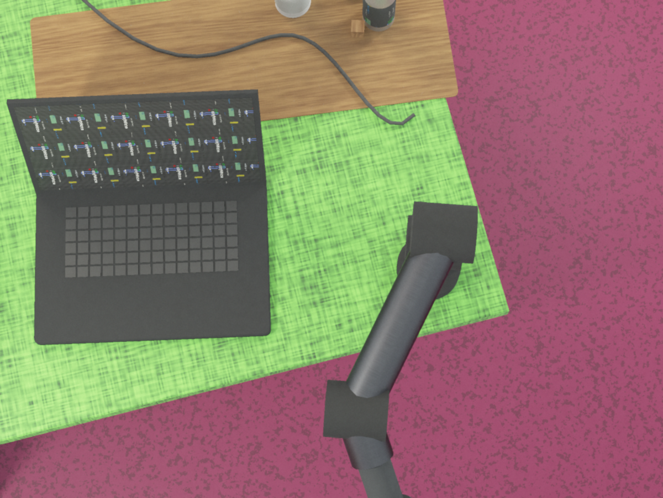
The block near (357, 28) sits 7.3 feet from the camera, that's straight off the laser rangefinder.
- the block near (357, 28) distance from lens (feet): 7.3
